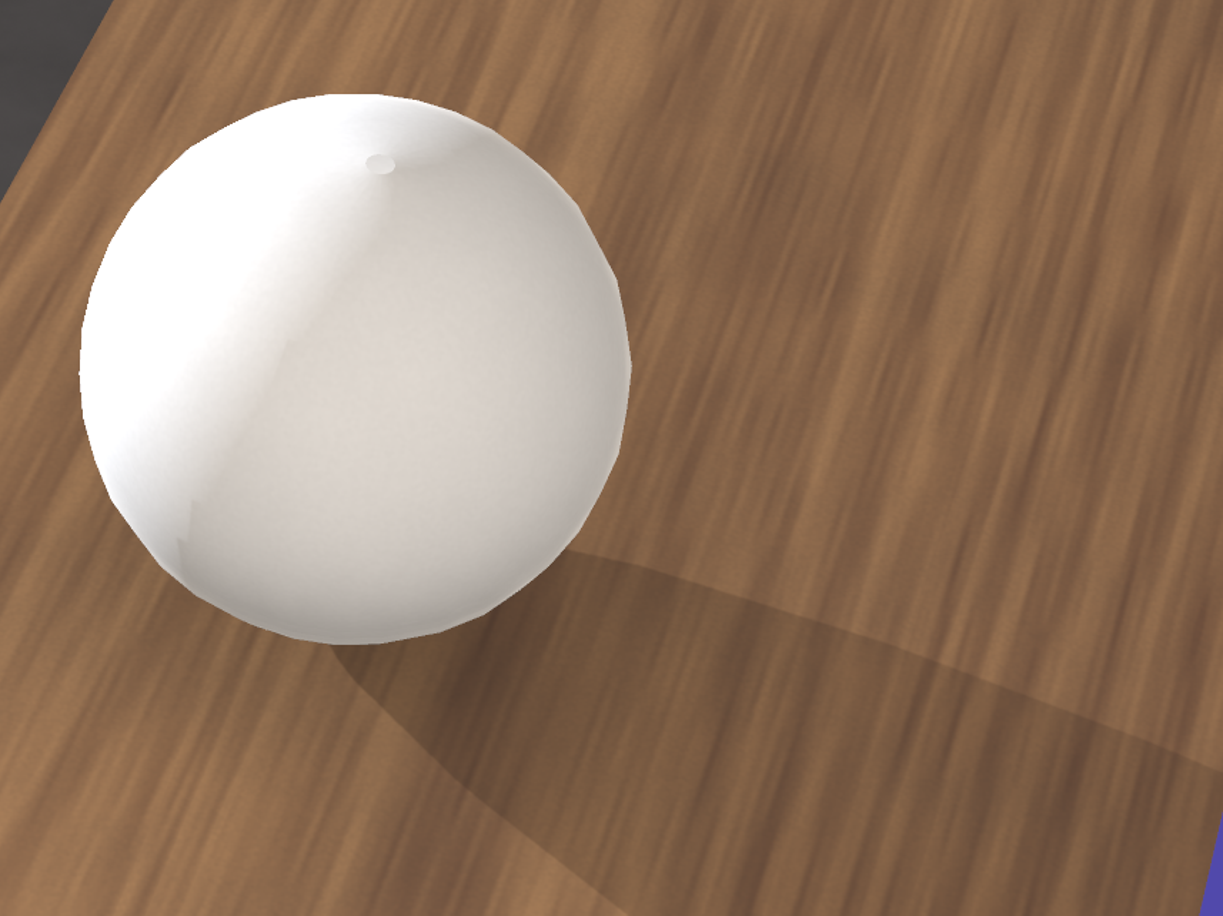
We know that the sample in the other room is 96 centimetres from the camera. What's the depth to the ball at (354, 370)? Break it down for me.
Physical size ≈ 6.5 cm
Opposite edges: (109, 246), (600, 491)
Size in pixels = √((600 − 109)² + (491 − 246)²) = 549 px
Focal length ≈ 4660 px
Depth = focal length × physical size ÷ size in pixels = 4660 × 6.5 ÷ 549 = 55.2 cm
